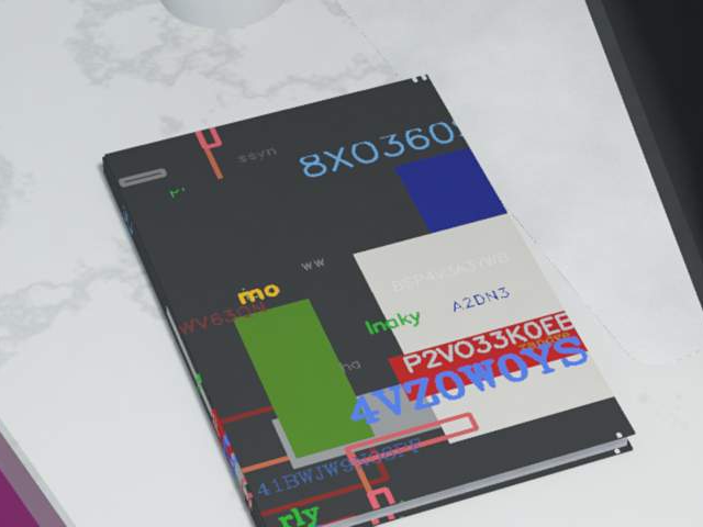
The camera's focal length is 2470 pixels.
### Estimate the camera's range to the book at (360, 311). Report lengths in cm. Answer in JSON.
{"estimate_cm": 83.7}

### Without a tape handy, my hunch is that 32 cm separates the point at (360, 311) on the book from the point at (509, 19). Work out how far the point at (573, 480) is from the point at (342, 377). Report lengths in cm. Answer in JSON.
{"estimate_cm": 8.3}

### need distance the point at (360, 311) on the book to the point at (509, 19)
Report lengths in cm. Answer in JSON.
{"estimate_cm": 17.1}

